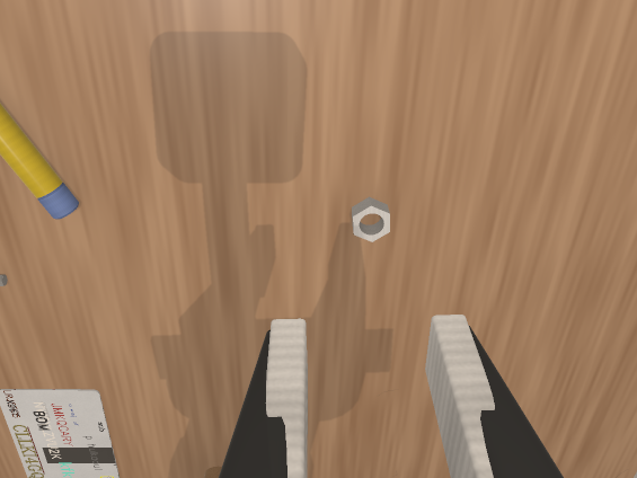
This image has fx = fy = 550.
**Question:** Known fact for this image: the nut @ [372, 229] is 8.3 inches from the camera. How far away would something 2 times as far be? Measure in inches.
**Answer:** 16.6 inches

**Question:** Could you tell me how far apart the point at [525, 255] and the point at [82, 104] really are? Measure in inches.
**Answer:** 7 inches

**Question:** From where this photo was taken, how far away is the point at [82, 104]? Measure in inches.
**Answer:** 7.3 inches

